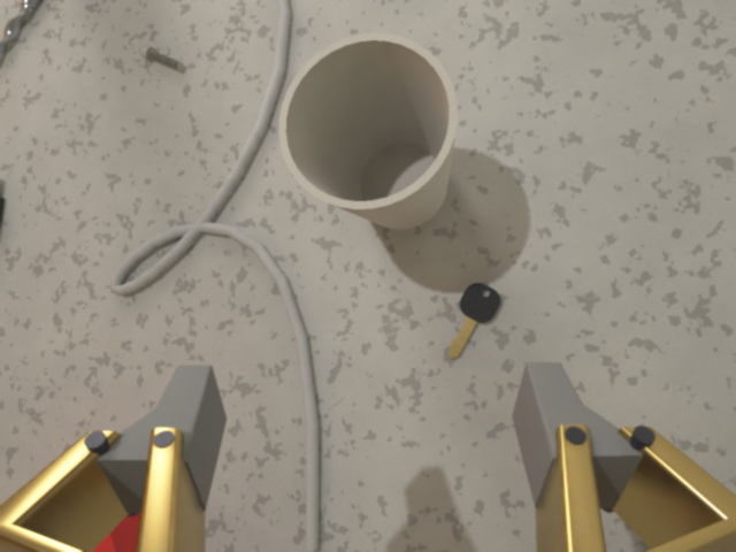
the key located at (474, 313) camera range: 27.4 centimeters.
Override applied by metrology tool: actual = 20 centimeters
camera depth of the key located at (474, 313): 20 centimeters.
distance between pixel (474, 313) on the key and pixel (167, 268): 12.5 centimeters.
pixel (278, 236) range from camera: 22.3 centimeters.
